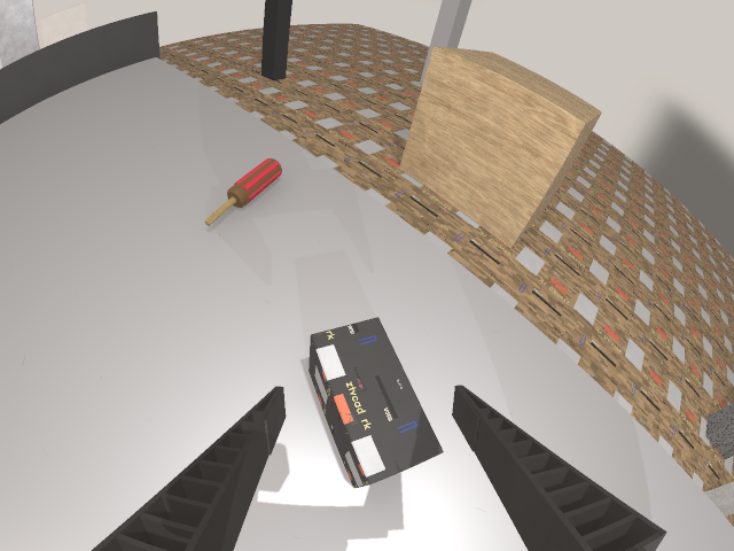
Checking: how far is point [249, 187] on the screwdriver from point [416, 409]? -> approx. 25.5 centimetres
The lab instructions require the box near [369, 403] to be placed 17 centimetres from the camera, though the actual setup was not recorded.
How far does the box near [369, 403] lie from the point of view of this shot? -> approx. 16.2 centimetres
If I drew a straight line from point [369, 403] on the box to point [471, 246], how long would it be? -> approx. 120.3 centimetres
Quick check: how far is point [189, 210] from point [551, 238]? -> approx. 157.1 centimetres
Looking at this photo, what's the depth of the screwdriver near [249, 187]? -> approx. 30.5 centimetres
